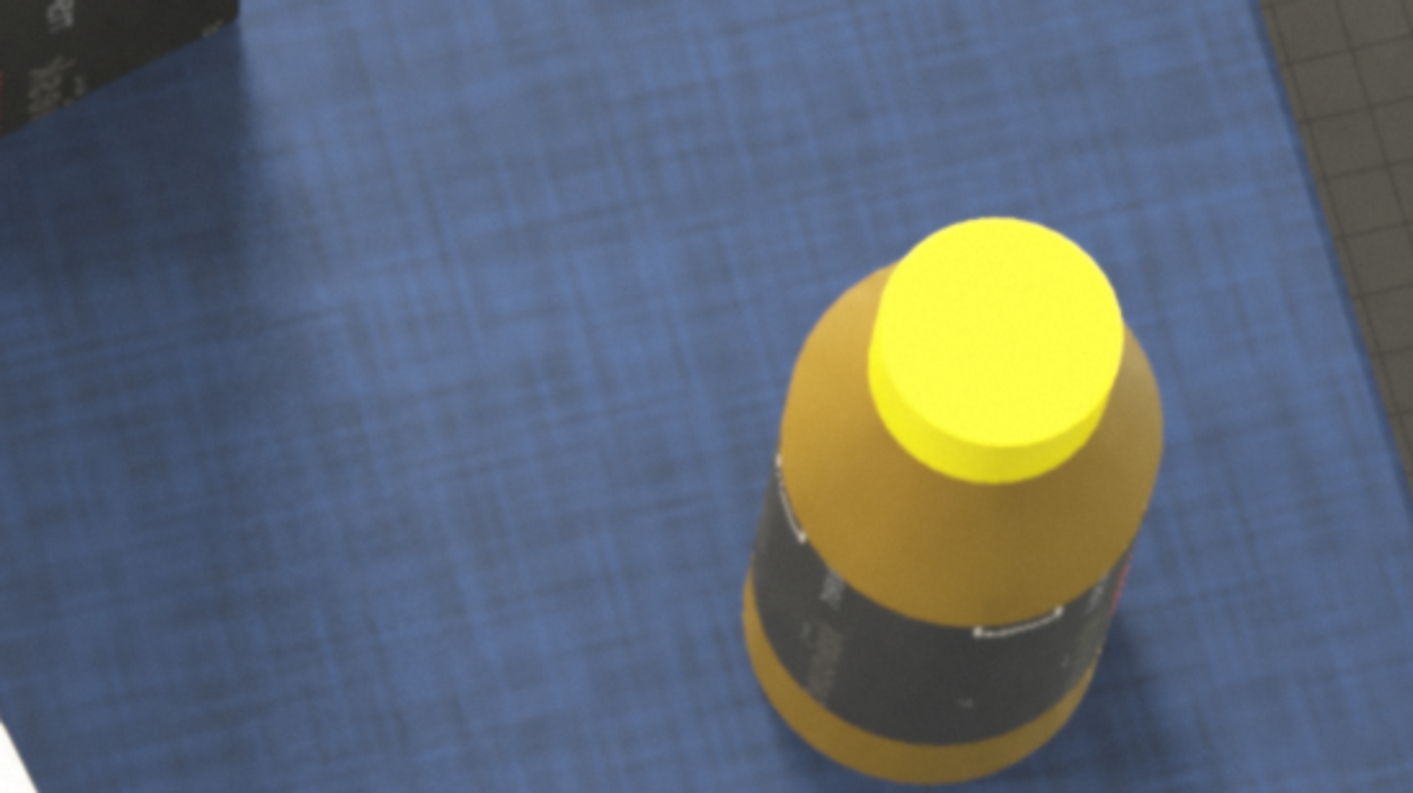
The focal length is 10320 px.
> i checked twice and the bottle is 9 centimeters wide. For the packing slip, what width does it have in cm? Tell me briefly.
9 centimeters
